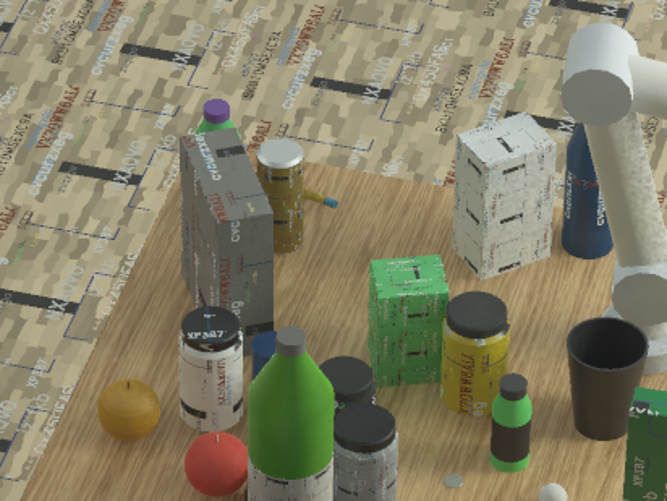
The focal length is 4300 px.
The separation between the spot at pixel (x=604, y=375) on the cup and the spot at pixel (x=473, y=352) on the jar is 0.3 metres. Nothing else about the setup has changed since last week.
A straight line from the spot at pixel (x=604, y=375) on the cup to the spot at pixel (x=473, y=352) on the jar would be 0.3 metres long.
